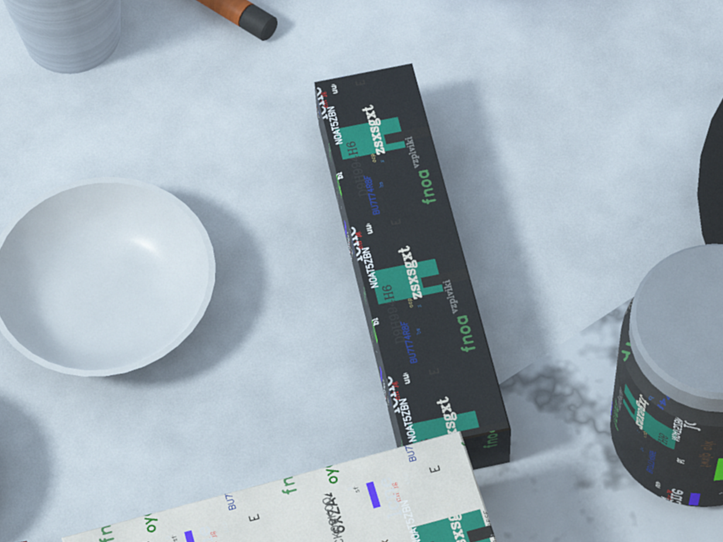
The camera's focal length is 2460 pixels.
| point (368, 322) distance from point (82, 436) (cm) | 13.6 |
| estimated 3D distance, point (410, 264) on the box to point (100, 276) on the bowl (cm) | 14.6 |
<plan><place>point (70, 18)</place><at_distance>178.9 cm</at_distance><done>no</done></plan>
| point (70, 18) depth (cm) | 113.6 |
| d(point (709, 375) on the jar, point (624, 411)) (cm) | 6.3 |
